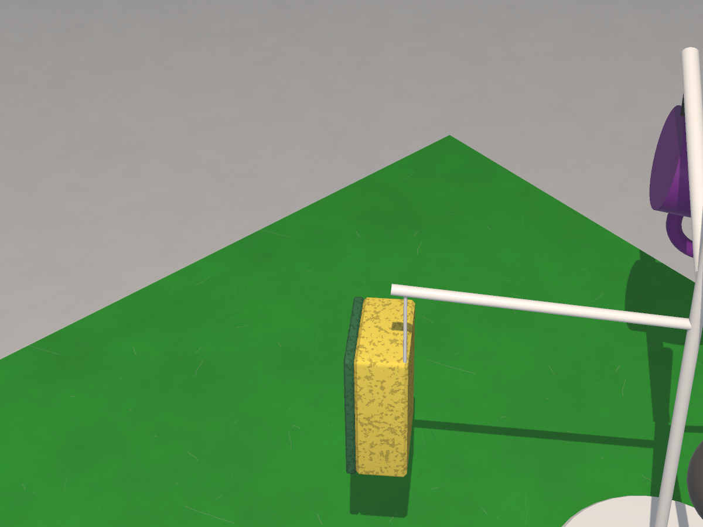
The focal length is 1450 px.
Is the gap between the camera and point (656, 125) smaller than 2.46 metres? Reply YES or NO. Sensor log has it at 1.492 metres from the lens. YES
